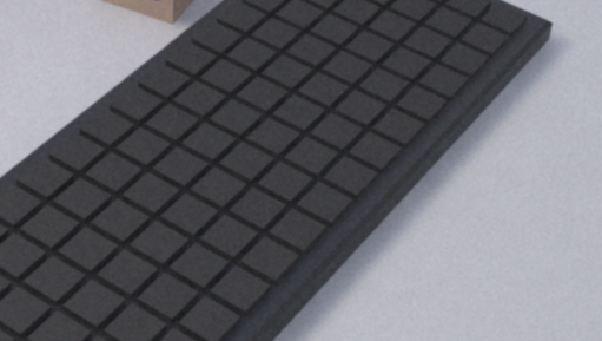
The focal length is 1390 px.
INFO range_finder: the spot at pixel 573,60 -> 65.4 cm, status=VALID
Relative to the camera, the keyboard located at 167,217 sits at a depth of 53.8 cm.
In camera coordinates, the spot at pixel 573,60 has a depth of 65.4 cm.
